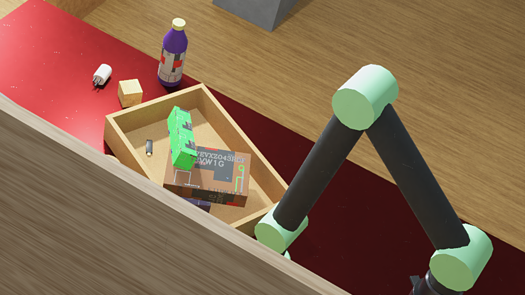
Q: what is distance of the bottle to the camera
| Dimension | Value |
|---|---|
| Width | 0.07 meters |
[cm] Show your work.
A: Actual span ≈ 7.0 cm (from the question)
Opposite edges: (162, 50), (185, 54)
Apparent span = √((185 − 162)² + (54 − 50)²) = 23 px
Focal length ≈ 730 px
Distance from the camera = focal length × actual span / apparent span = 730 × 7.0 / 23 = 222.2 cm
